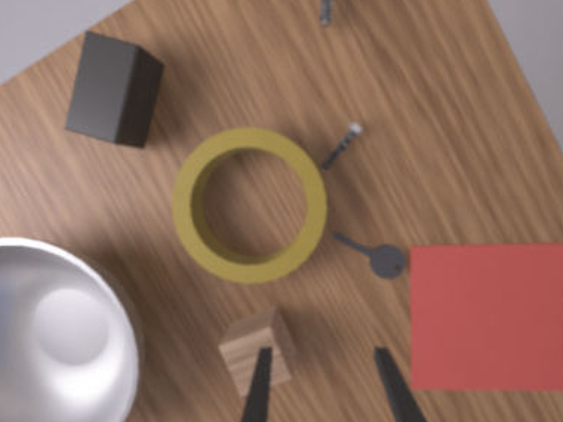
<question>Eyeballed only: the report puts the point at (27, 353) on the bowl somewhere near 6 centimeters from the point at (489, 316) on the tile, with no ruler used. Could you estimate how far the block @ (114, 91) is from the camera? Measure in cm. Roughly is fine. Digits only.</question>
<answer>20</answer>
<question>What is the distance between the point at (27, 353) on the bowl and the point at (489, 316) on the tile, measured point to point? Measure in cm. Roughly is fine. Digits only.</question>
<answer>34</answer>
